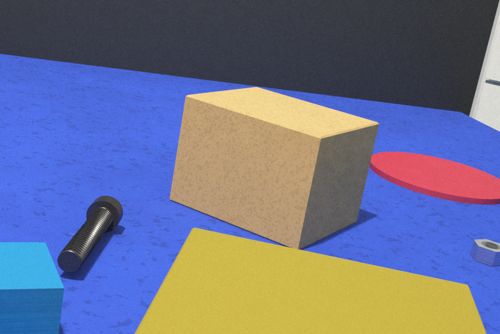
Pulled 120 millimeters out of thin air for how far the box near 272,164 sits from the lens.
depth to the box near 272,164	387 millimeters
